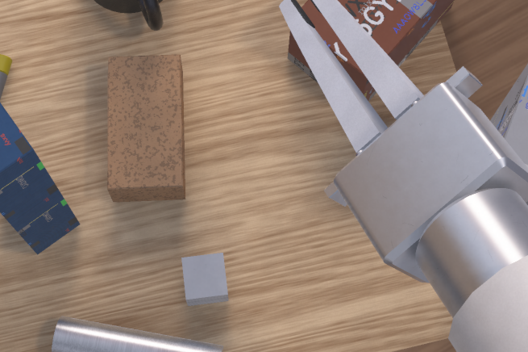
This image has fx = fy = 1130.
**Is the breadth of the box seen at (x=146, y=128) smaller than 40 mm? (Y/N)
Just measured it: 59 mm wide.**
N

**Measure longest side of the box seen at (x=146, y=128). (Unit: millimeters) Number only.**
114

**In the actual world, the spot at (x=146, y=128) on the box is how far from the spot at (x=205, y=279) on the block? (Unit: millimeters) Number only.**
125

